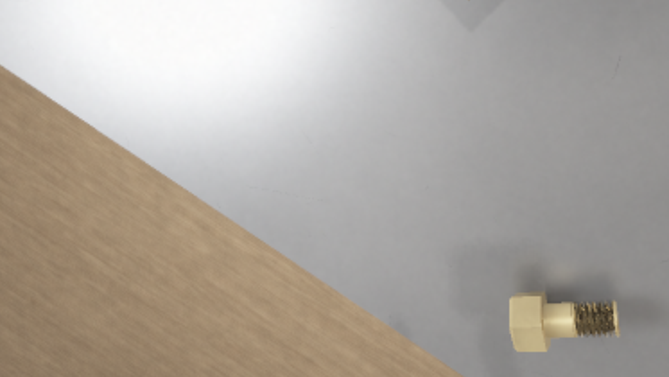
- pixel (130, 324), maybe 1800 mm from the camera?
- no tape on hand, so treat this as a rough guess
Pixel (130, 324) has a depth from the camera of 2182 mm.
